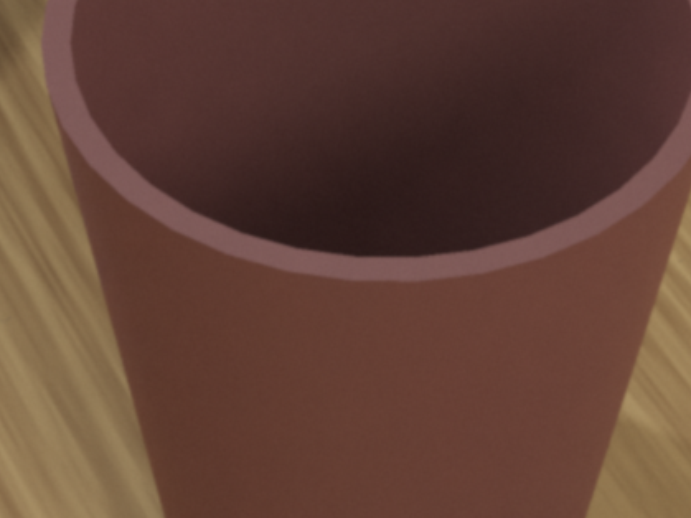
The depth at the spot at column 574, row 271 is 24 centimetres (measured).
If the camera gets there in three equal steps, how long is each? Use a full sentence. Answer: That comes to 8 centimetres.
